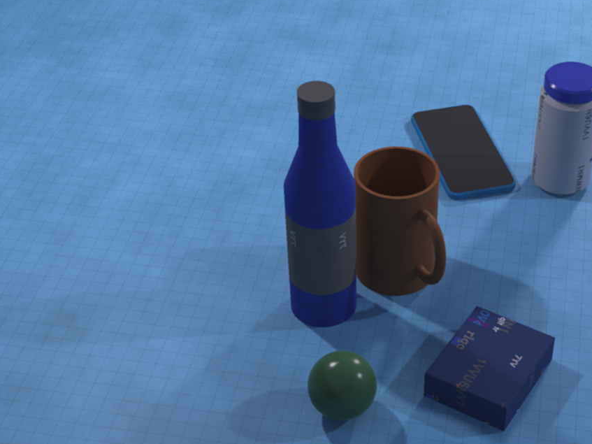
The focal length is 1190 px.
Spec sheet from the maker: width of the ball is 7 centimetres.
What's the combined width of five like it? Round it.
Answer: 35 centimetres.
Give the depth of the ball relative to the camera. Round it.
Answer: 120 centimetres.
